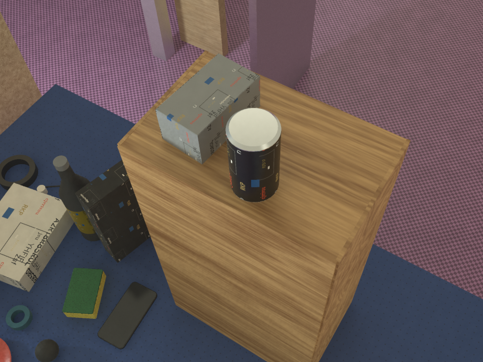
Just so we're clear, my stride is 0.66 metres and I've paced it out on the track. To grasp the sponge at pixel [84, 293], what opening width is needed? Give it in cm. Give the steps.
Depth ≈ 129.1 cm
Edges: (68, 289), (100, 296)
Span in the image = √((100 - 68)² + (296 - 289)²) = 33 px
Focal length ≈ 550 px
Real span = depth · span in the image / focal length = 129.1 · 33 / 550 = 7.7 cm
